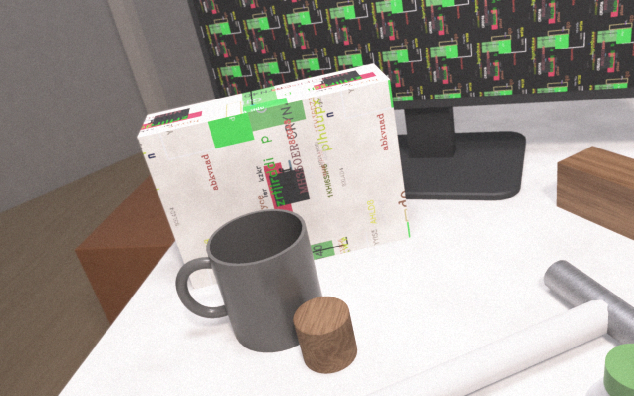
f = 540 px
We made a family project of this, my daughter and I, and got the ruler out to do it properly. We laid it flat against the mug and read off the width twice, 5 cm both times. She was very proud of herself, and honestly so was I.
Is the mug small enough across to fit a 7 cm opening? Yep.
